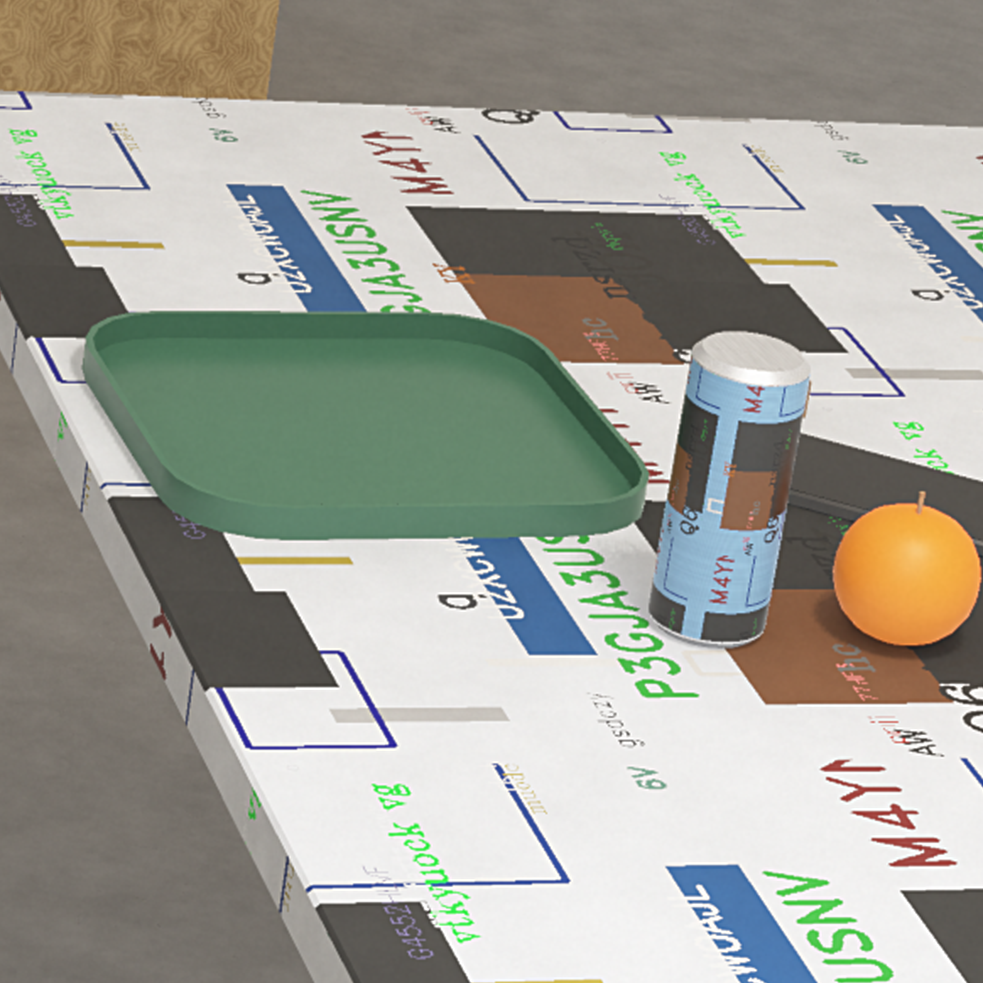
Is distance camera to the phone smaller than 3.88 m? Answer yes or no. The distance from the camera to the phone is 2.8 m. Yes
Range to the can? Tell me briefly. The camera is 2.54 m from the can.
